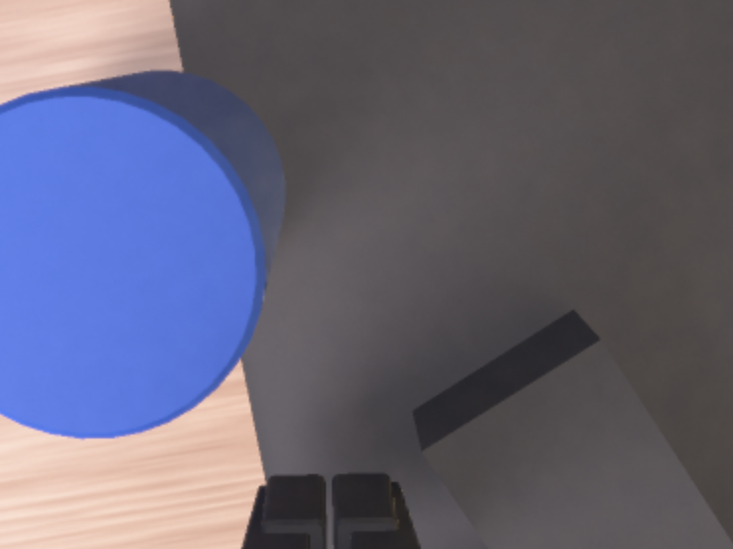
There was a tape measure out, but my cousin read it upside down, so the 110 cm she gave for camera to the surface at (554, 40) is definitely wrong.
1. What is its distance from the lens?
14.6 cm
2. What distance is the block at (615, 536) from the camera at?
14.4 cm
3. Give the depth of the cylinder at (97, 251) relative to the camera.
9.7 cm
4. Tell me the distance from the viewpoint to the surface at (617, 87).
14.8 cm
